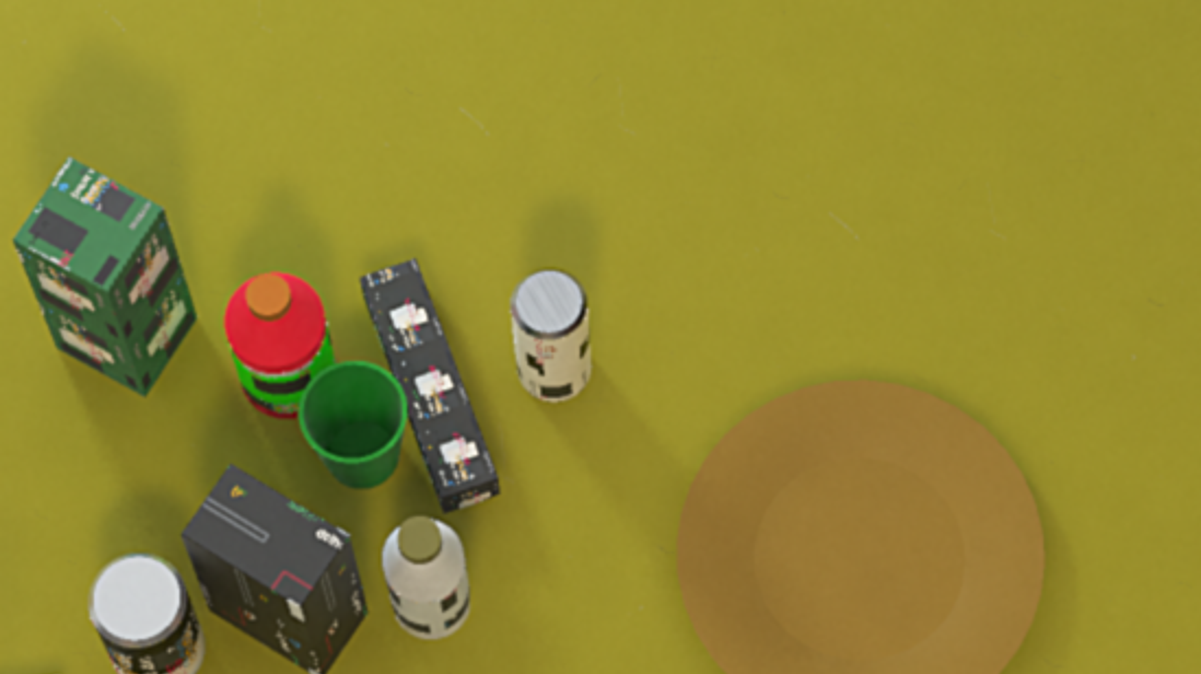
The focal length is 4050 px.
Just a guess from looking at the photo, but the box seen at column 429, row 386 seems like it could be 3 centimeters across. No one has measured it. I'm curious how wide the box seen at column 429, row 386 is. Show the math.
Distance ≈ 286.8 cm
Endpoints: (406, 394), (457, 375)
Span in pixels = √((457 − 406)² + (394 − 375)²) = 54 px
Real span = distance × span in pixels / focal length = 286.8 × 54 / 4050 = 3.8 cm
